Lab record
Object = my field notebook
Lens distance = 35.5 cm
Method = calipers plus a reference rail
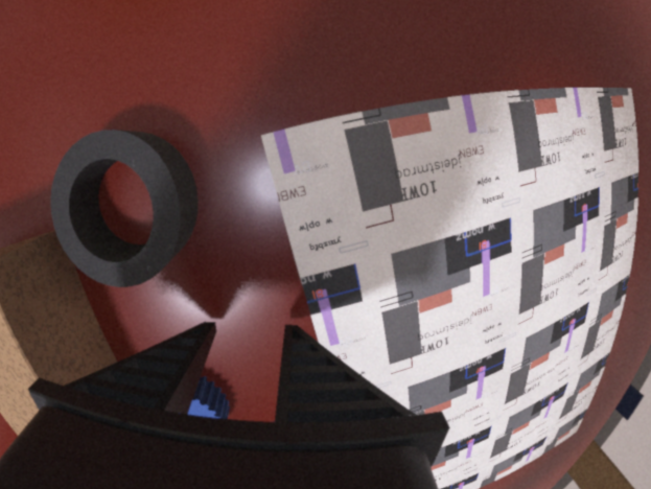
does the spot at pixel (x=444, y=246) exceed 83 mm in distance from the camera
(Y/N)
Y
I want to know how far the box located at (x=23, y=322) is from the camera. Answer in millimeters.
63 mm
